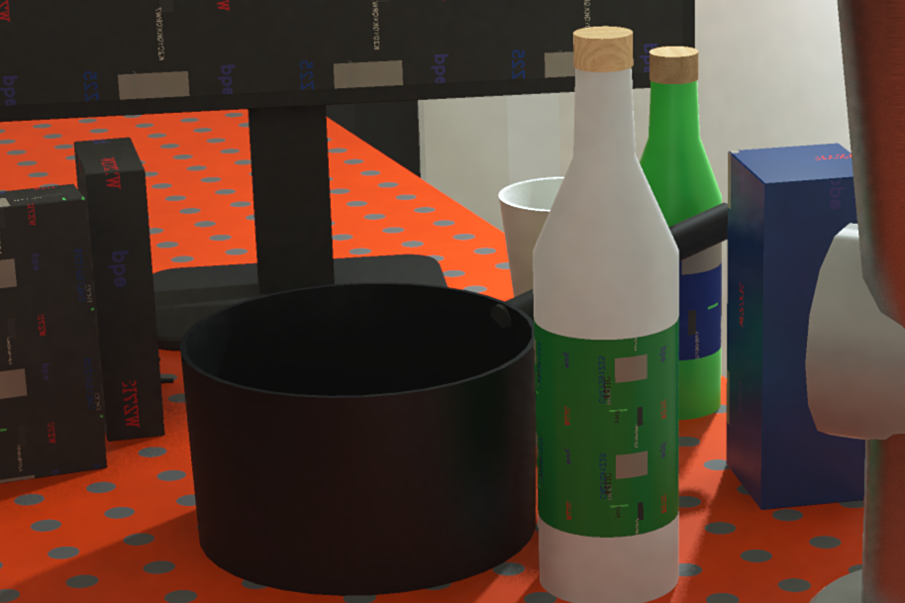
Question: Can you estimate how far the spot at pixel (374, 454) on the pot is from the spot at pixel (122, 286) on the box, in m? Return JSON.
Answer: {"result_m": 0.3}

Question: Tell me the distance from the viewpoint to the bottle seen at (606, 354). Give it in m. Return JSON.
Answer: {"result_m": 1.29}

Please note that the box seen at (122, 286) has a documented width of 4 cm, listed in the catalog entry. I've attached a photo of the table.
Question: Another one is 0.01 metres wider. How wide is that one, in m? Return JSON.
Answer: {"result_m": 0.05}

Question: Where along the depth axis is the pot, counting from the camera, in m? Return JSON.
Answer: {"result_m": 1.45}

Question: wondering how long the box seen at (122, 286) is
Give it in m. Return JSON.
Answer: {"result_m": 0.21}

